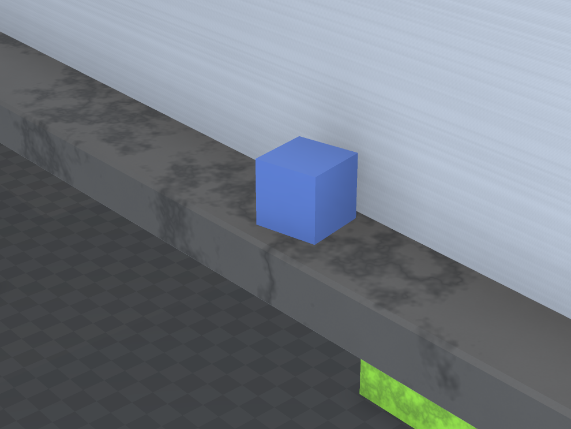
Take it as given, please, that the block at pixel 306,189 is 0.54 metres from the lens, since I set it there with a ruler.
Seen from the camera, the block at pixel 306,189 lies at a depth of 0.54 metres.
